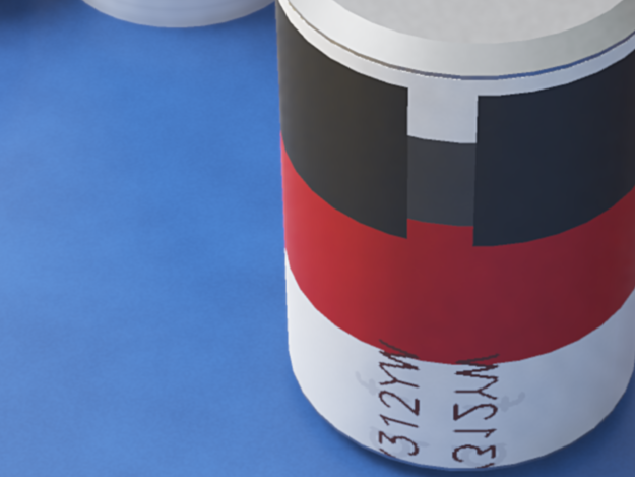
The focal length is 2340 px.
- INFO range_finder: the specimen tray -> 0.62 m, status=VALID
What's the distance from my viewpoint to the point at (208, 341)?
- 0.508 m
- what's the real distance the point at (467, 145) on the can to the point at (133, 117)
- 0.166 m
